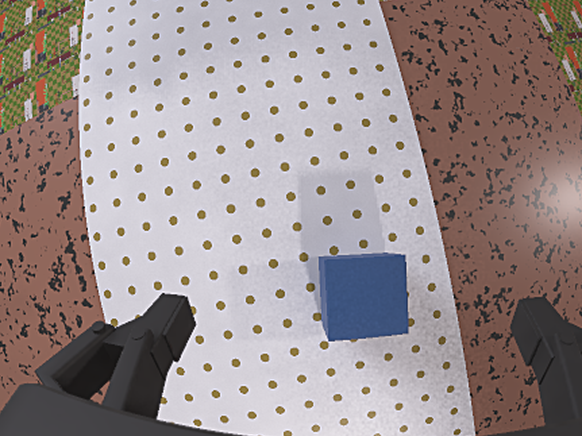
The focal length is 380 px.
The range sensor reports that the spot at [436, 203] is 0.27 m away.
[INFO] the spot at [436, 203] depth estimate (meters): 0.27
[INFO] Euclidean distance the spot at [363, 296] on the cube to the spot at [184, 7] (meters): 0.27
